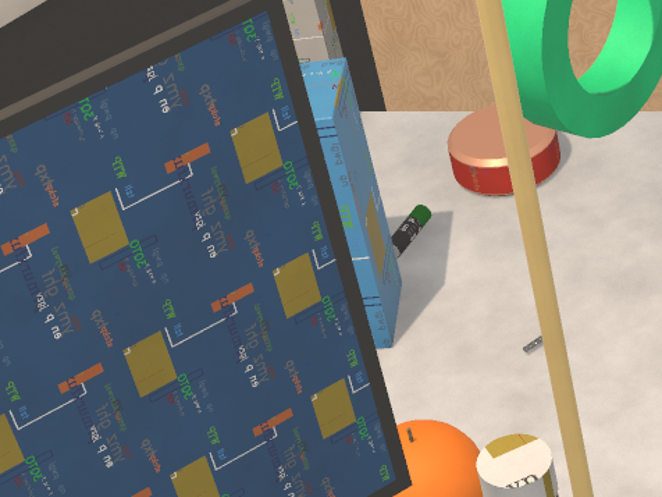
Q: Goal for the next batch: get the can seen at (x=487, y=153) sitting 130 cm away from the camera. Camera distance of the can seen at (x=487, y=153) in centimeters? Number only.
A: 134.4
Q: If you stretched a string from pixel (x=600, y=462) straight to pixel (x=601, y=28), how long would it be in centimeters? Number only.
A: 69.9
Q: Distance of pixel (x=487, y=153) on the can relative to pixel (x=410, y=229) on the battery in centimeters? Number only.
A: 8.4
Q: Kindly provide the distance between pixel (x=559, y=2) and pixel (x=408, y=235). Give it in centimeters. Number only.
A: 57.3
